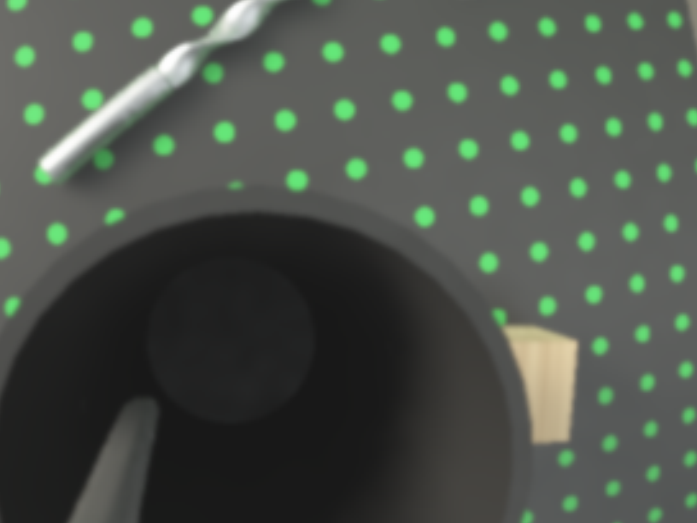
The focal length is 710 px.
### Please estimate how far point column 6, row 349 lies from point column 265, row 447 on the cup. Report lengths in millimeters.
I get 104 mm.

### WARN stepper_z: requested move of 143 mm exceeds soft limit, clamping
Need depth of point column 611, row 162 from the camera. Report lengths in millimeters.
Close to 212 mm.

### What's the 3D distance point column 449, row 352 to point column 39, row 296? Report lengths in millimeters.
~57 mm

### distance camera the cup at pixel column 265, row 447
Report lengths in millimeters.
It's roughly 172 mm from the lens.

